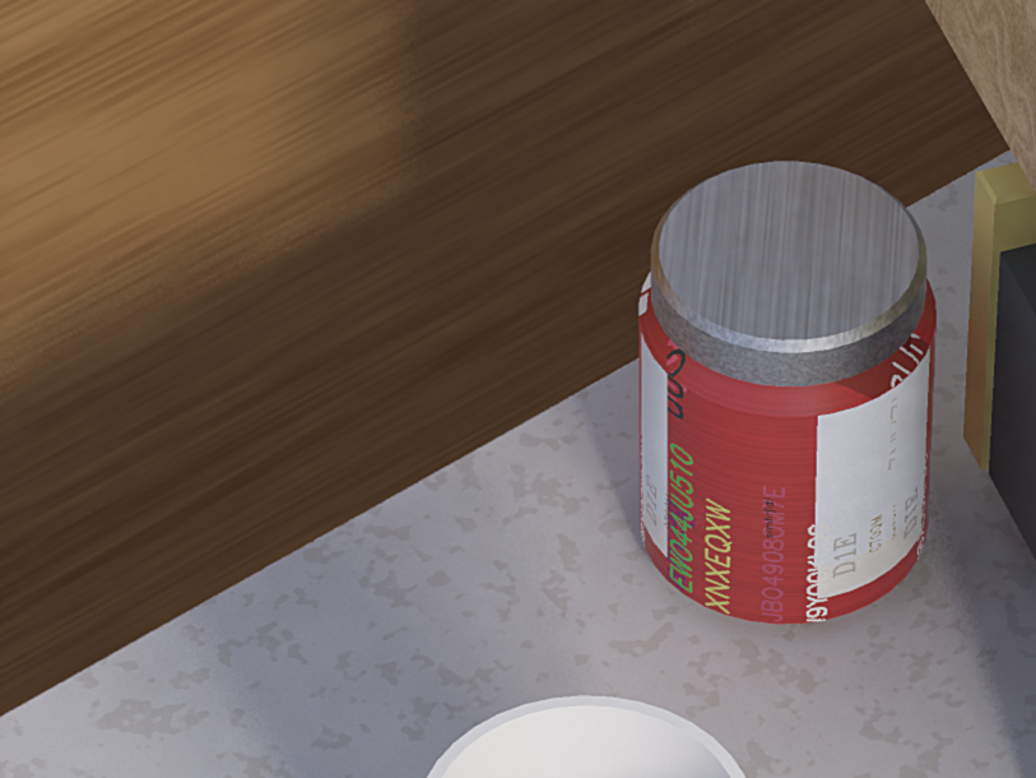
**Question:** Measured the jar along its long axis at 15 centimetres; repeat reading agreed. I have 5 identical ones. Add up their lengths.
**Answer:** 75 centimetres.

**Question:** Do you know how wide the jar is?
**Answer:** 9 centimetres.

